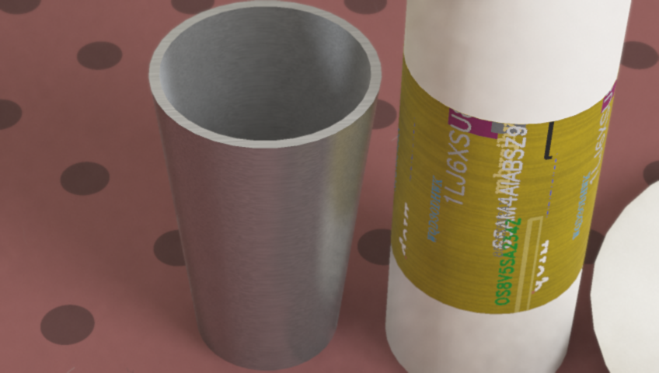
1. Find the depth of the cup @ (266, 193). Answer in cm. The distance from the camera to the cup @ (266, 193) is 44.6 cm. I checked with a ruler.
44.6 cm.
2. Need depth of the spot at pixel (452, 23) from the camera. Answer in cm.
41.3 cm.
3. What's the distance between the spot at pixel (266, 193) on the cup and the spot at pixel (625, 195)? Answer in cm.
17.3 cm.
